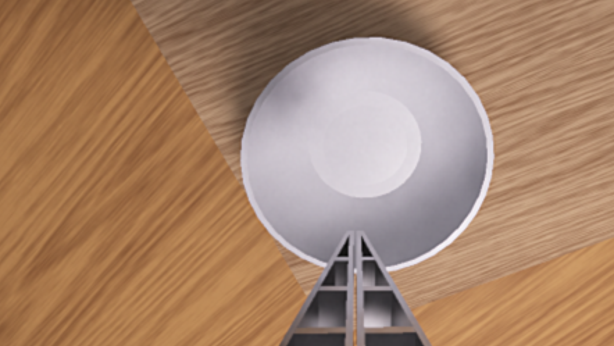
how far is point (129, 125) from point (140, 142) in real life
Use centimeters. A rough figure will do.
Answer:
1
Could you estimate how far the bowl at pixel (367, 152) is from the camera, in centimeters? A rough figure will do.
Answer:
21
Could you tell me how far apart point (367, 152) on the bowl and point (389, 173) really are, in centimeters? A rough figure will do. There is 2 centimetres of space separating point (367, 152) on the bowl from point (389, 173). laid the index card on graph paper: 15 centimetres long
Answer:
2
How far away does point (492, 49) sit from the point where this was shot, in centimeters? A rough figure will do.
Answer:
18
